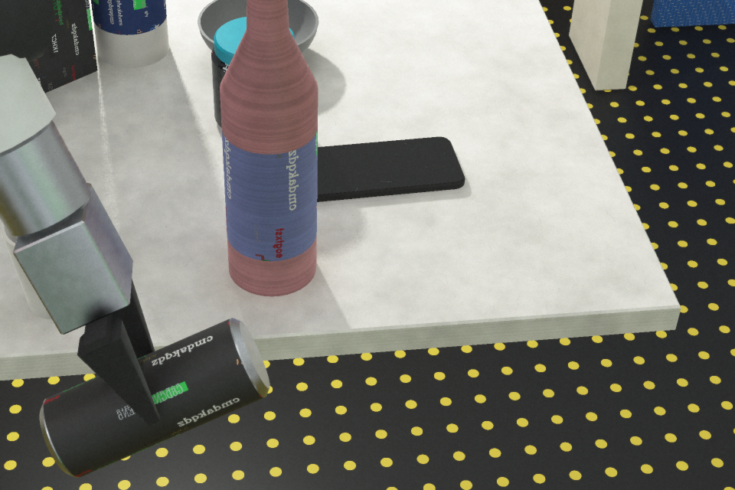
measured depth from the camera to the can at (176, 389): 76.9 cm
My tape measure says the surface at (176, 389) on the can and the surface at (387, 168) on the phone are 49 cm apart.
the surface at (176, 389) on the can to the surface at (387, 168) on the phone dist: 49 cm
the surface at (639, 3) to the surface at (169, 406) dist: 206.7 cm
